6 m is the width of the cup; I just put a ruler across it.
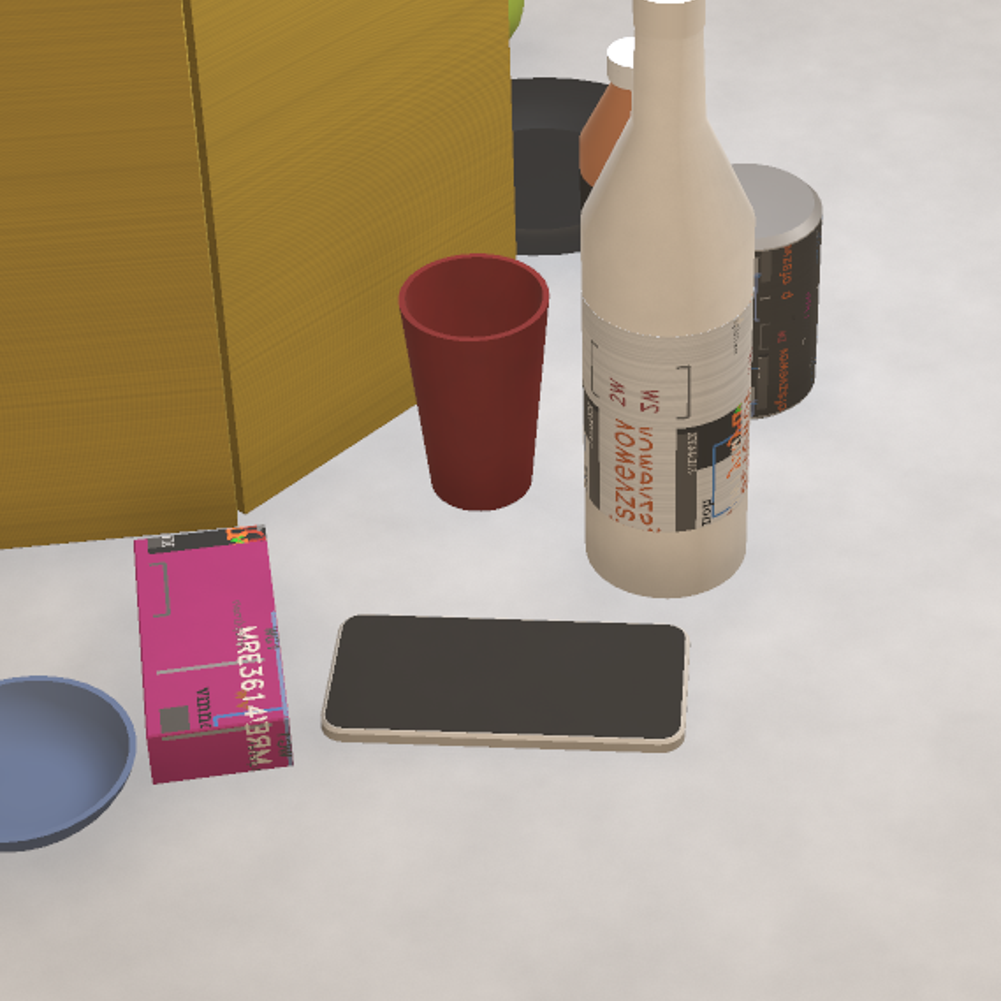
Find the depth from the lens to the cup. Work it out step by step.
6 m can't be right, so I'll go by the picture.
Actual span ≈ 5.9 cm
Opposite edges: (414, 382), (540, 382)
Apparent span = 540 - 414 = 126 px
Focal length ≈ 2820 px
Depth = focal length * actual span / apparent span = 2820 * 5.9 / 126 = 132.0 cm
